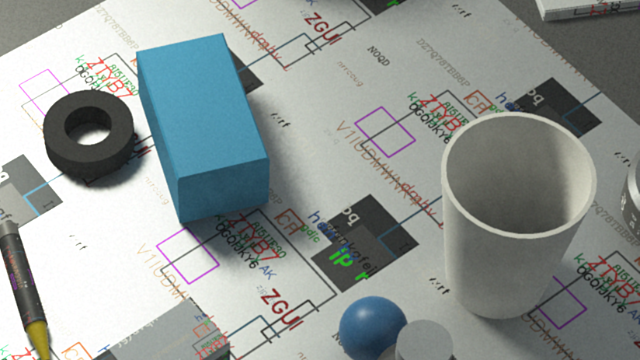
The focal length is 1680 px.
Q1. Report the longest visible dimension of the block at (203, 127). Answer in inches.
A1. 4.7

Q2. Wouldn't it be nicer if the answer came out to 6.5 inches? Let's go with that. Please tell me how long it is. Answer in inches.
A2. 4.7

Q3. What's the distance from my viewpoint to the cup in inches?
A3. 41.7

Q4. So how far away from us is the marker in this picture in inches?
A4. 41

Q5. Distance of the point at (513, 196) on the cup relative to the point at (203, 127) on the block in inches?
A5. 8

